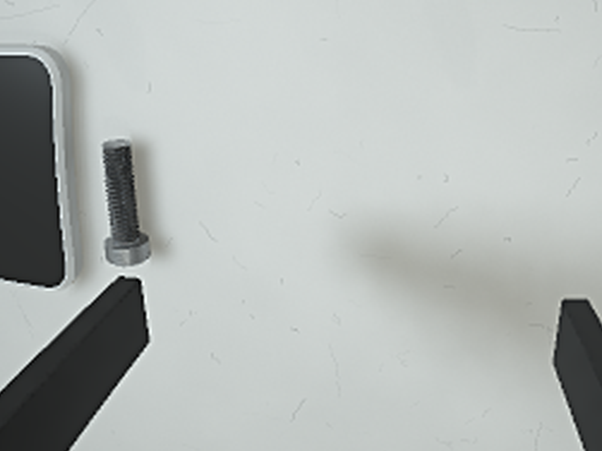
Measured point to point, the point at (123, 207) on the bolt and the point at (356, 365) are 7.7 centimeters apart.
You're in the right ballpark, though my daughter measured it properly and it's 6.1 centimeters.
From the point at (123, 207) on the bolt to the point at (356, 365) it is 6.1 centimeters.
